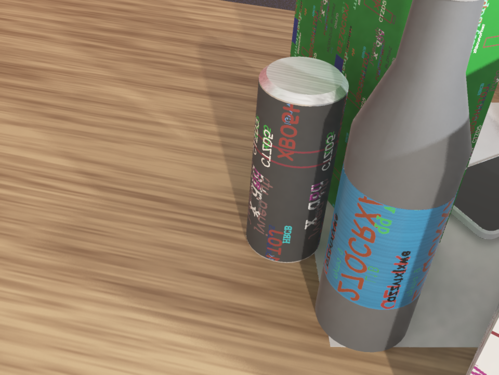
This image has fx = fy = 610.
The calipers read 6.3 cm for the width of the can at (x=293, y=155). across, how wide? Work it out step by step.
True span ≈ 6.3 cm (as stated)
No estimate is needed, so the answer is 6.3 cm.
